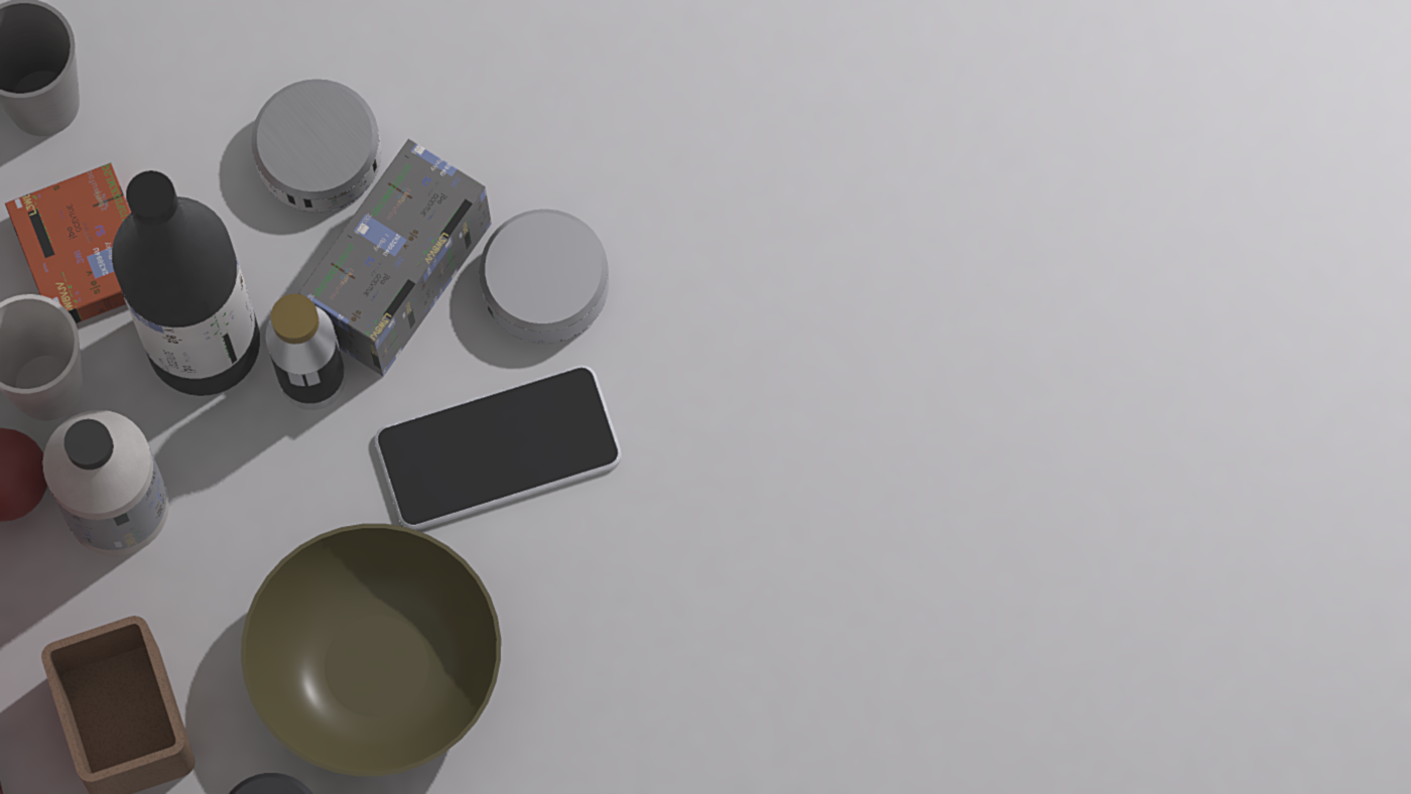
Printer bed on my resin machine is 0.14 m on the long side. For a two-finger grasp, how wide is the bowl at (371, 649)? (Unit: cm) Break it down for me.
Depth ≈ 333.4 cm
Edges: (241, 649), (500, 649)
Size in the image = 500 − 241 = 259 px
Focal length ≈ 5170 px
Physical size = depth × size in the image / focal length = 333.4 × 259 / 5170 = 16.7 cm
